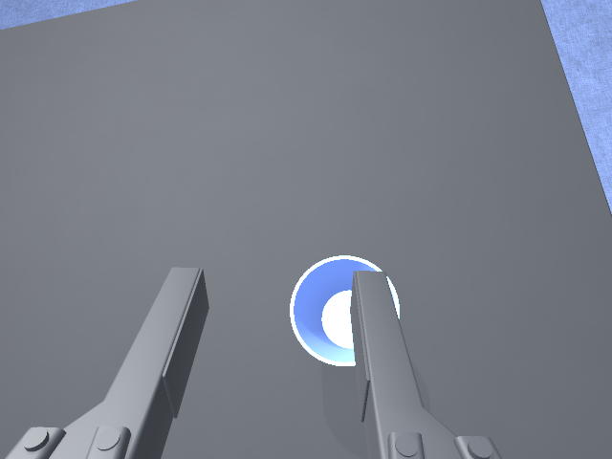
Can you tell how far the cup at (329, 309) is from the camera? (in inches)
16.4
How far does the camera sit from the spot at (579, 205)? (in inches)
16.2
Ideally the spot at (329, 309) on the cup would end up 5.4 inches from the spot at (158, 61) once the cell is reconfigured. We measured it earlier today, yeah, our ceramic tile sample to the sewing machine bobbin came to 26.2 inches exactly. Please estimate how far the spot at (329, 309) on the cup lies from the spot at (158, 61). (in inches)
15.9
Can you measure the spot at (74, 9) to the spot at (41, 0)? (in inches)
6.4
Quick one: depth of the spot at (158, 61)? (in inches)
22.1
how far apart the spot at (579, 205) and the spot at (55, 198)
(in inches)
23.3
